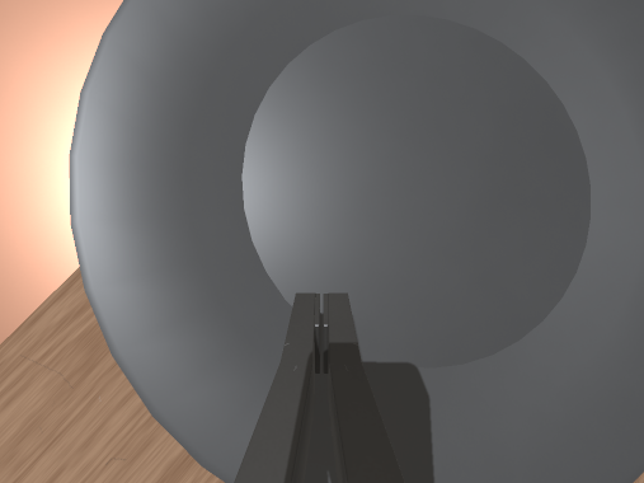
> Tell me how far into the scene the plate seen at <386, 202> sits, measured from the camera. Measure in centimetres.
16cm
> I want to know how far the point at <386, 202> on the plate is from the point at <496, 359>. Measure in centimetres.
8cm
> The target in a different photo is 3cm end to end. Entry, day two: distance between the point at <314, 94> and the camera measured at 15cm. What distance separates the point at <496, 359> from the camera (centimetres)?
15cm
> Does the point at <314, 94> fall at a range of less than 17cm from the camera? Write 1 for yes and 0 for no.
1
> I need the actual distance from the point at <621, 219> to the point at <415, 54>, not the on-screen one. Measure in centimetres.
11cm
